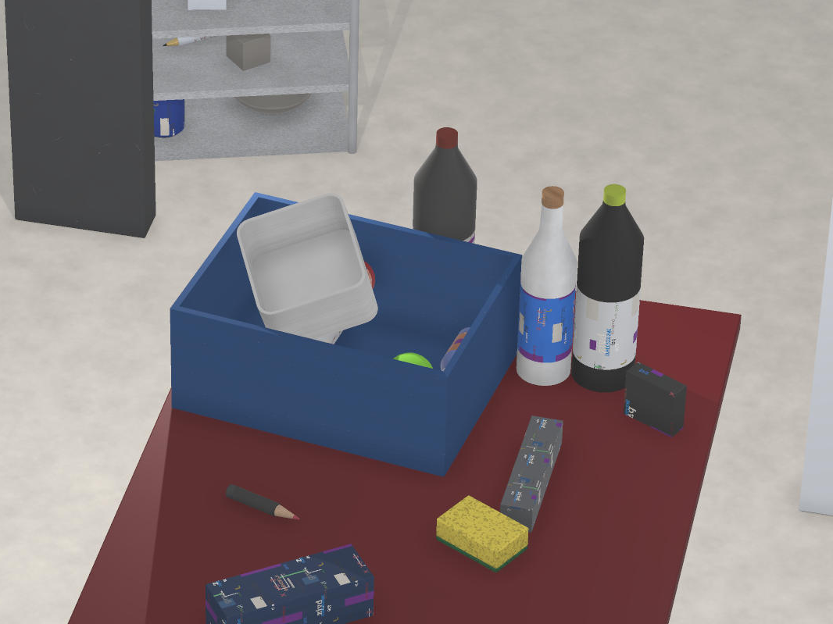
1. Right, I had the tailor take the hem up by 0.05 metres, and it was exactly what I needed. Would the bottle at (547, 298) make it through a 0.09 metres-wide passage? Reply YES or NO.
YES.
